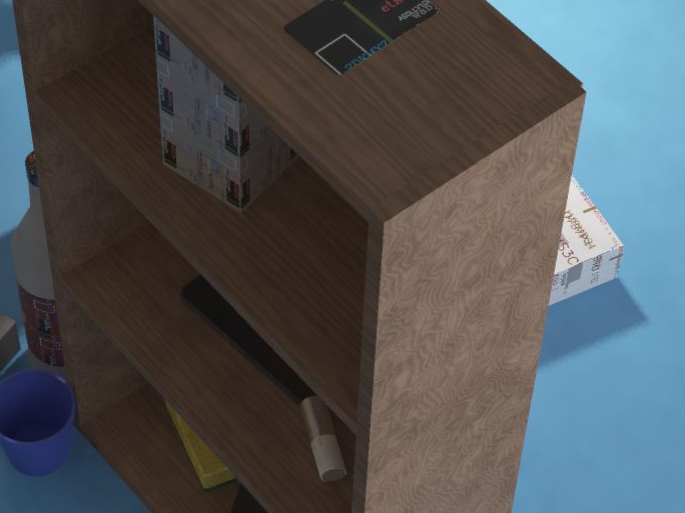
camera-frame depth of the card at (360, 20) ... 1.33 m
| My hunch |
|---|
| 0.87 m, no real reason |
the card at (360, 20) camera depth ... 1.33 m
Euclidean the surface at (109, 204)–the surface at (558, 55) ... 0.71 m
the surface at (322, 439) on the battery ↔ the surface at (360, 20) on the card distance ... 0.46 m
